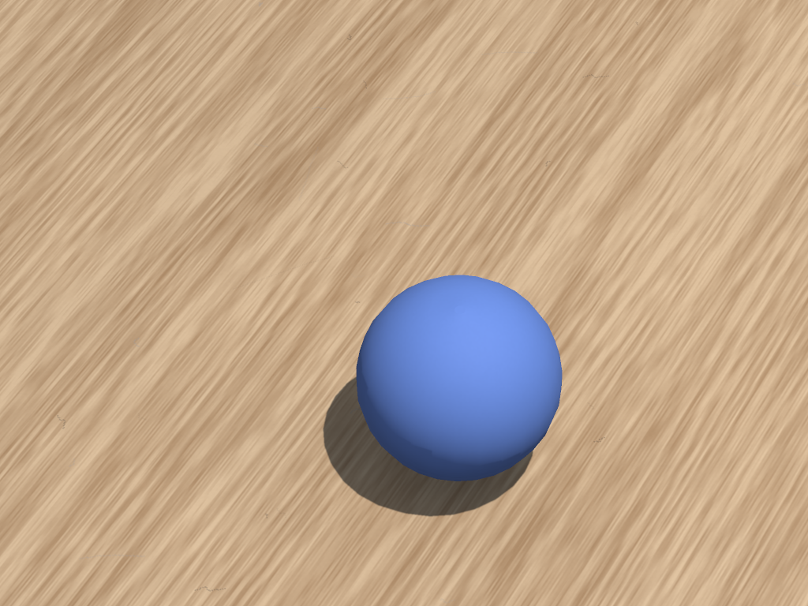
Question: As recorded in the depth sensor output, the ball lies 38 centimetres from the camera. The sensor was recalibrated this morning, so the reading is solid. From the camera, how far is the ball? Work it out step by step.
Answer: Distance ≈ 38.0 cm (given)
So the depth is 38.0 cm.
